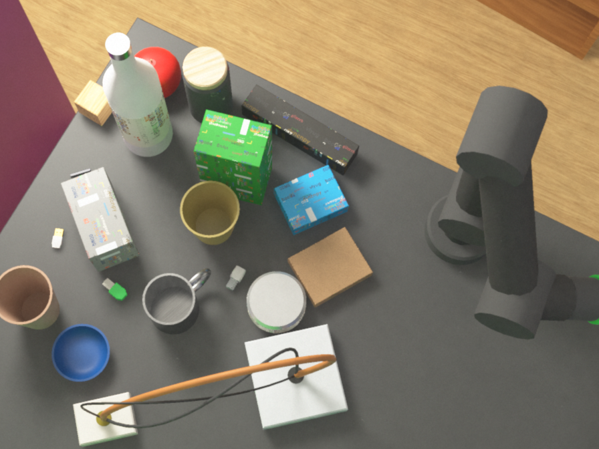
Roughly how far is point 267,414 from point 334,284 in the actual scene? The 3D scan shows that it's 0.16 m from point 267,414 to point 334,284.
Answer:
0.16 m
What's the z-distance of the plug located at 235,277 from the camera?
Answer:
1.09 m
